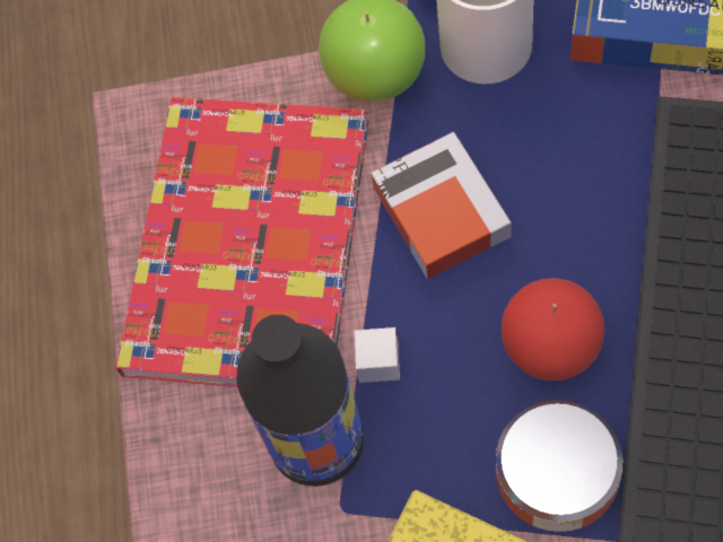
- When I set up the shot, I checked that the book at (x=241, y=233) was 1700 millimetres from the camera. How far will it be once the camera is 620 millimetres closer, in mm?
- 1080 millimetres.
